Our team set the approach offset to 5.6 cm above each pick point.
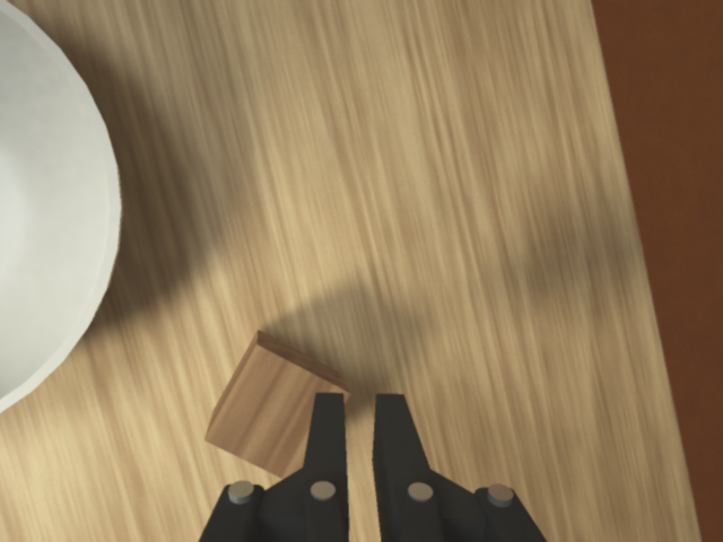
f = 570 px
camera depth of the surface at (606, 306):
22.5 cm
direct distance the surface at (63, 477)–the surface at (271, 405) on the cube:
8.4 cm
